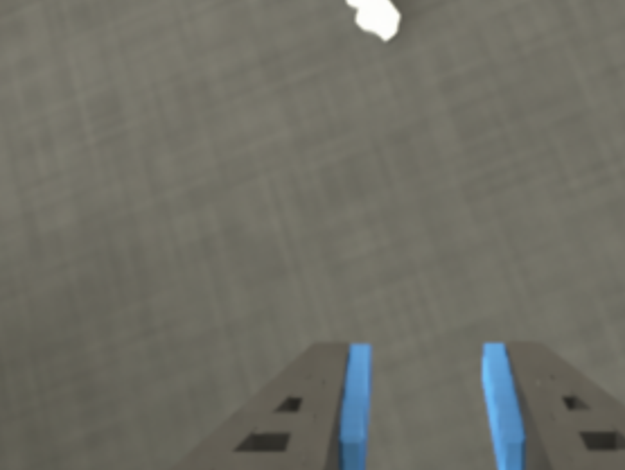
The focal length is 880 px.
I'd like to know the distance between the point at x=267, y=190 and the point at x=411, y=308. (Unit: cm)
4.3
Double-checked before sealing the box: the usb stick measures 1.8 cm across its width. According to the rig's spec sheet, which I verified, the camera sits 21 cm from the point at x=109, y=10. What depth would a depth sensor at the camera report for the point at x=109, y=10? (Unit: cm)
21
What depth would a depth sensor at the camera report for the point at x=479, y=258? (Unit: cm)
17.5
